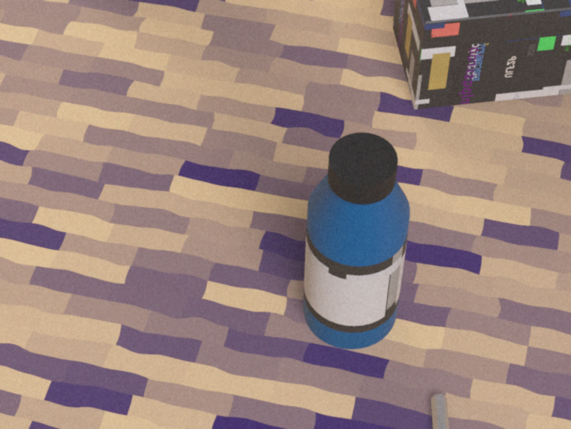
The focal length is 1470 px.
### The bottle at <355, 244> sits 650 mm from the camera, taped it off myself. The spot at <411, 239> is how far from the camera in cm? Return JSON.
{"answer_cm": 75.8}

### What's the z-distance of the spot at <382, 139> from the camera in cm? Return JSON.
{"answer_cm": 64.3}

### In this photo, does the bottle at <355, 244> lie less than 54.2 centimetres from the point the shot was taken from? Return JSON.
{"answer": false}

